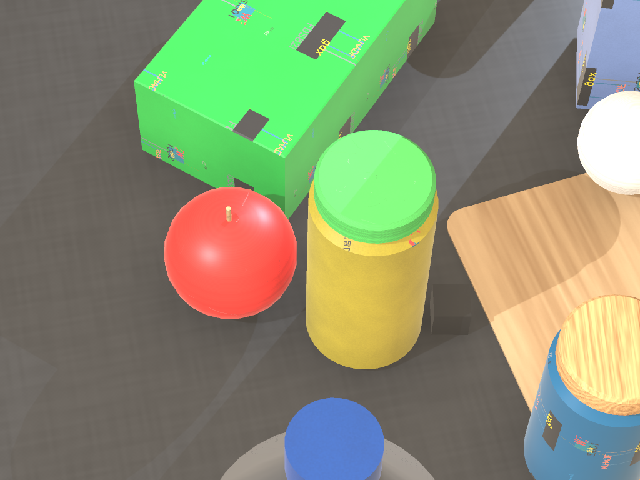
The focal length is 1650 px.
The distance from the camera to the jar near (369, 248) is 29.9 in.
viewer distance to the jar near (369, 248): 29.9 in
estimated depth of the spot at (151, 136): 36 in
